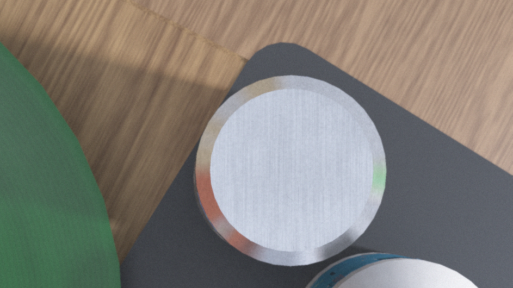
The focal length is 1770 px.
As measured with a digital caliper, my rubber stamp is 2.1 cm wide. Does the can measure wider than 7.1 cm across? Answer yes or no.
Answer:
no
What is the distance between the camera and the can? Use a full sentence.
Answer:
The can has a depth from the camera of 48.8 cm.
